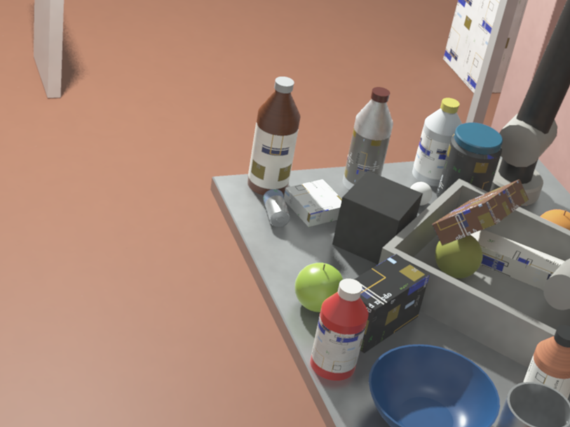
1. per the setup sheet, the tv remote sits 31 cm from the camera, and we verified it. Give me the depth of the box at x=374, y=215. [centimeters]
171 cm or so.
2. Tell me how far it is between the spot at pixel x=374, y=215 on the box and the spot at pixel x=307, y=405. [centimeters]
It comes to 86 cm.
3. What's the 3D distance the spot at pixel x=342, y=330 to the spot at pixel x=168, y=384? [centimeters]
About 105 cm apart.
